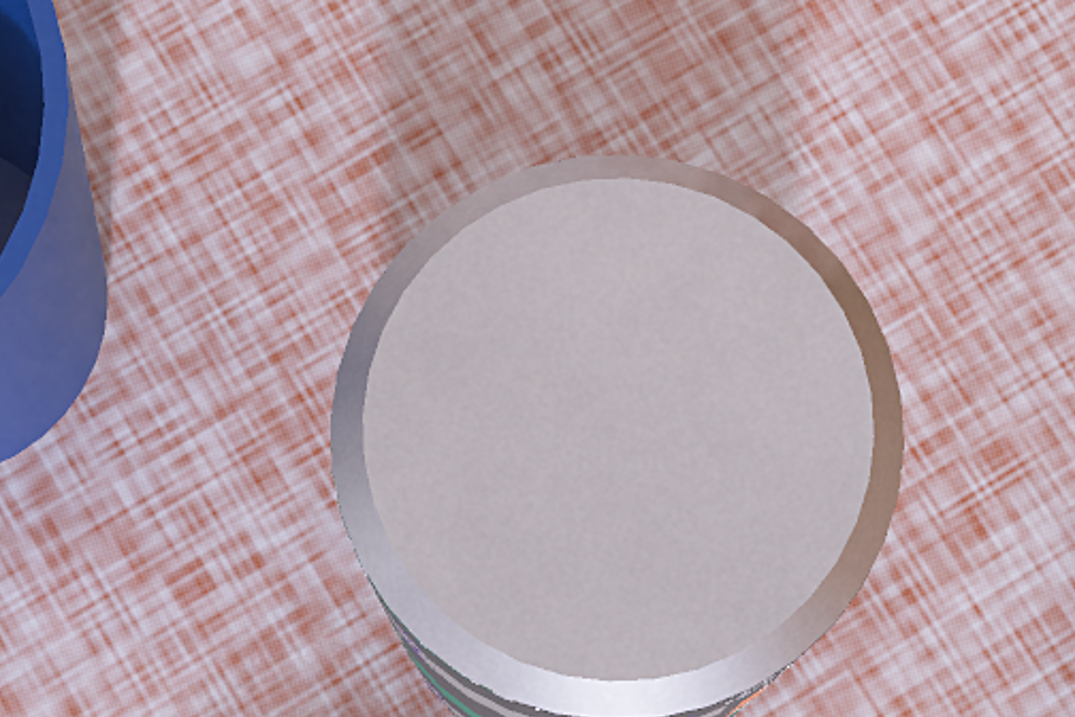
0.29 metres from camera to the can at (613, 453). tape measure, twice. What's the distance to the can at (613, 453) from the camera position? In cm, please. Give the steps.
Distance from the camera = 29.0 cm, as given
Answer: 29.0 cm
